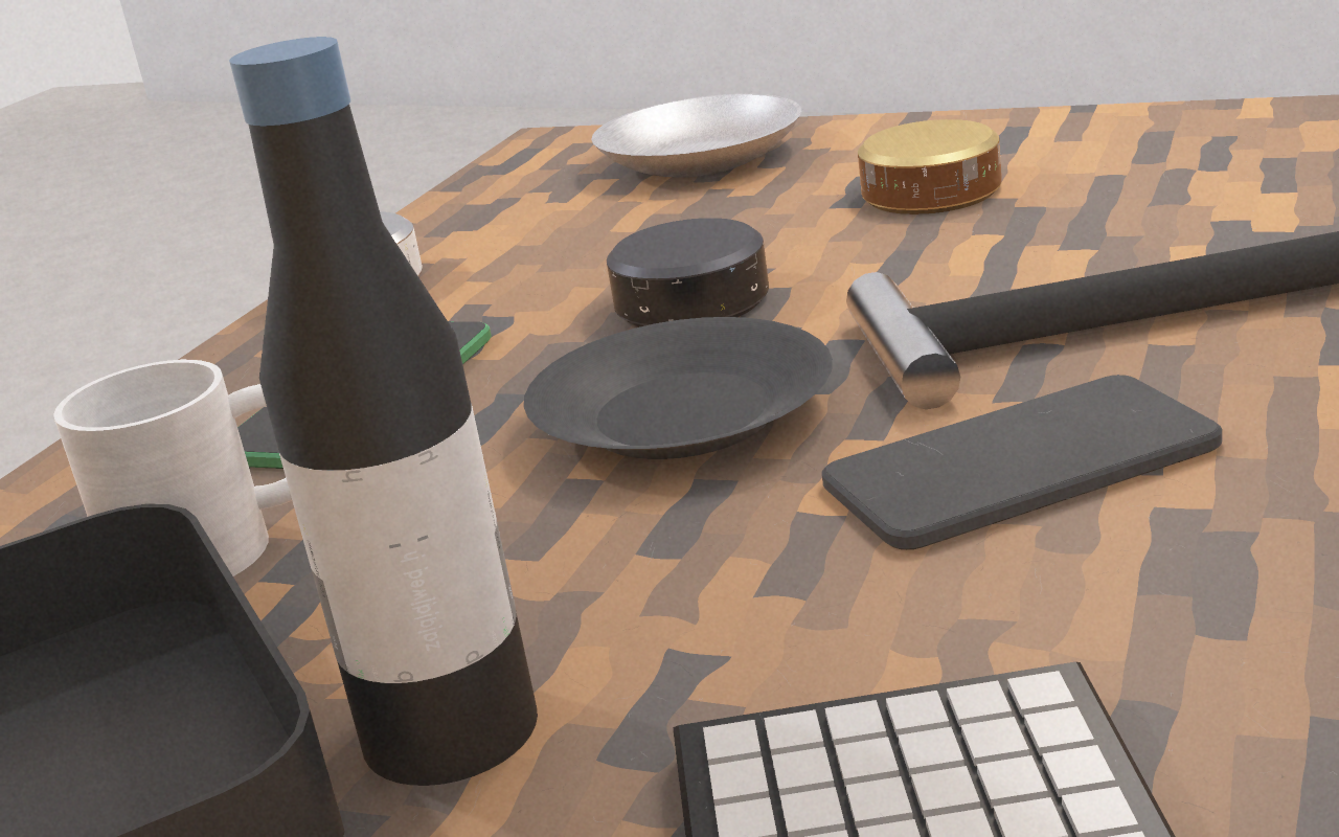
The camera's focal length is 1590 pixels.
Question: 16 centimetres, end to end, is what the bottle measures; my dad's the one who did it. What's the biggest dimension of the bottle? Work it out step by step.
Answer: Real size: about 16.0 cm (as stated)
There's nothing to calculate: the length is 16.0 cm.
